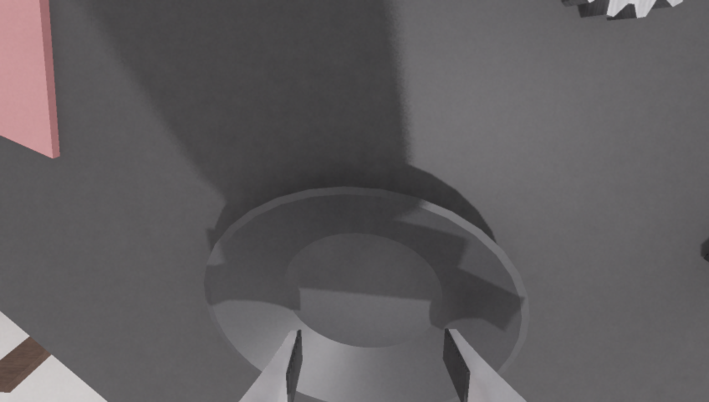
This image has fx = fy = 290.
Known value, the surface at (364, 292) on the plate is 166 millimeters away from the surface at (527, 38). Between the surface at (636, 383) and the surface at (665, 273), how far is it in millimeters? 113 millimeters.
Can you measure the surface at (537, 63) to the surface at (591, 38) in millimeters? 21 millimeters.
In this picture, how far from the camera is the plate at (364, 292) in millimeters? 198 millimeters.
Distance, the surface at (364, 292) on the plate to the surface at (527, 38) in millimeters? 166 millimeters.
